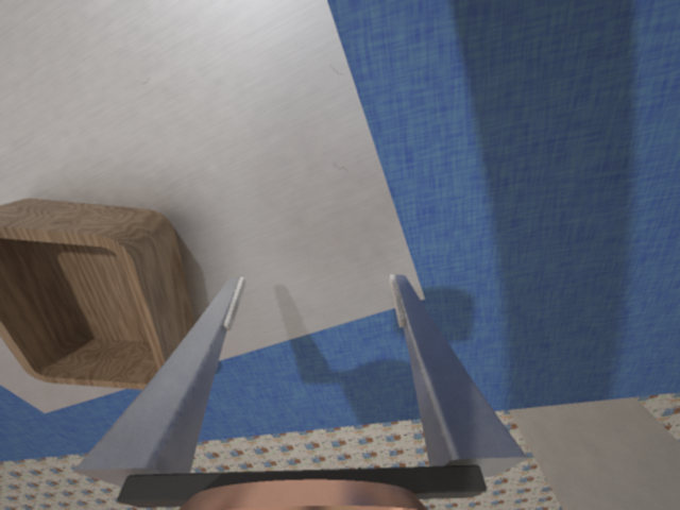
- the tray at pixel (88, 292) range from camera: 192 mm
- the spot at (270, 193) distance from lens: 159 mm
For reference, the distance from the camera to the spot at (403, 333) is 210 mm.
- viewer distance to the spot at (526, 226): 166 mm
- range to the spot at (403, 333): 210 mm
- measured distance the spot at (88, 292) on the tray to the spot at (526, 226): 297 mm
